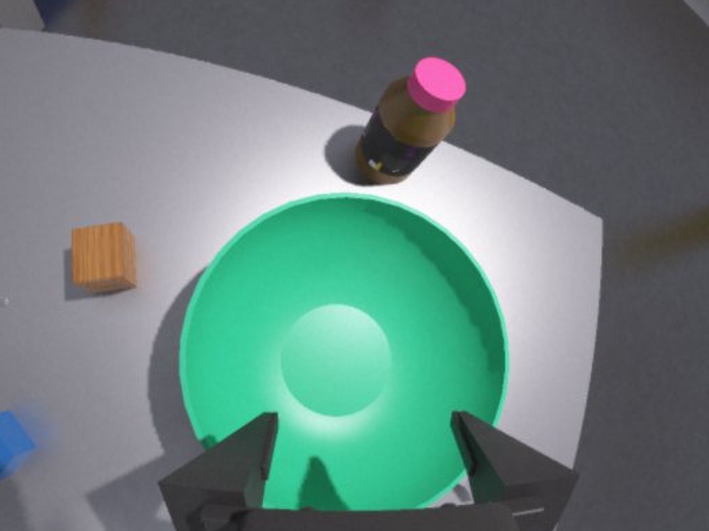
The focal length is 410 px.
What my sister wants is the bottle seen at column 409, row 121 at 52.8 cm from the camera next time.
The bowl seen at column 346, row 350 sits 25.7 cm from the camera.
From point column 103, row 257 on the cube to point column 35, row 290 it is 7.3 cm.
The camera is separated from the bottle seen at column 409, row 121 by 22.4 cm.
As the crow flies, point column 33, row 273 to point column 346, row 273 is 21.3 cm.
